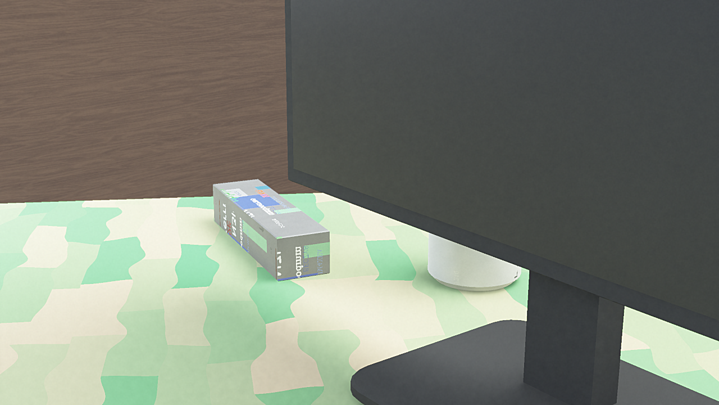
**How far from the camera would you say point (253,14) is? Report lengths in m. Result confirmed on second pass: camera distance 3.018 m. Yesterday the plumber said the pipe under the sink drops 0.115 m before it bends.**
3.018

